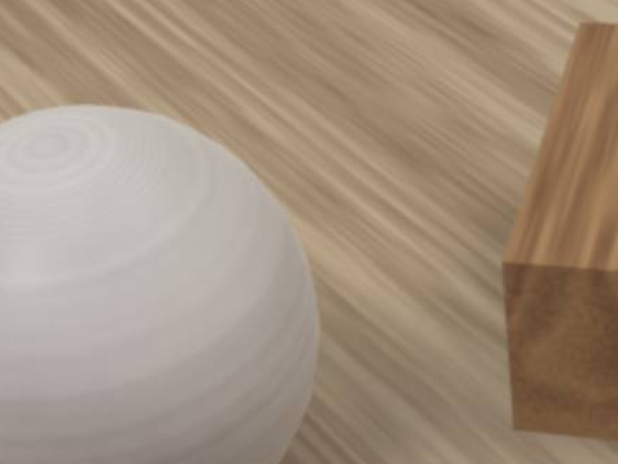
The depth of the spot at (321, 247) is 28.5 cm.
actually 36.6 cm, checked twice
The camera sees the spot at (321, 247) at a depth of 36.6 cm.
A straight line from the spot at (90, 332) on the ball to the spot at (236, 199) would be 3.3 cm long.
